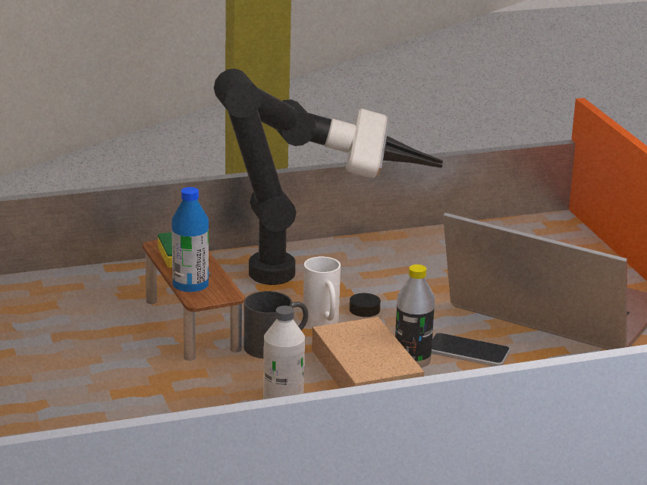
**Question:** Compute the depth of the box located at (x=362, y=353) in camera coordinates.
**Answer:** 9.1 ft

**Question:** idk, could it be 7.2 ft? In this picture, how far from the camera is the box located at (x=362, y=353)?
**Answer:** 9.1 ft

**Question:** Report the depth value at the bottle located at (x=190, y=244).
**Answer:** 9.1 ft

